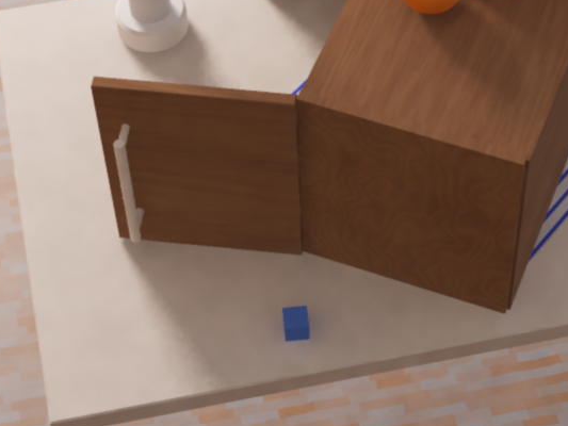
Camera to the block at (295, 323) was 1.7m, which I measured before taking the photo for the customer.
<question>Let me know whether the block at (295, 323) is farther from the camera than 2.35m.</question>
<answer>No</answer>
